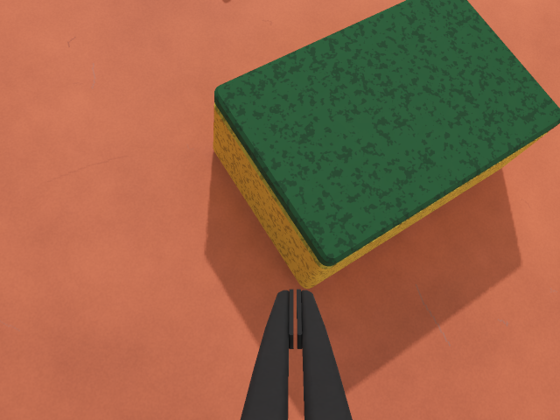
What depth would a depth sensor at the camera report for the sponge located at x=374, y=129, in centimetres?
Around 15 cm
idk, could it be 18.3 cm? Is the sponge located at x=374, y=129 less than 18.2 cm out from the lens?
Yes
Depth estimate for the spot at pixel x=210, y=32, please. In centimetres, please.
Around 20.1 cm
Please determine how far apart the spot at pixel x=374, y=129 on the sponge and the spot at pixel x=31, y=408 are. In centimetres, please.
Around 13 cm
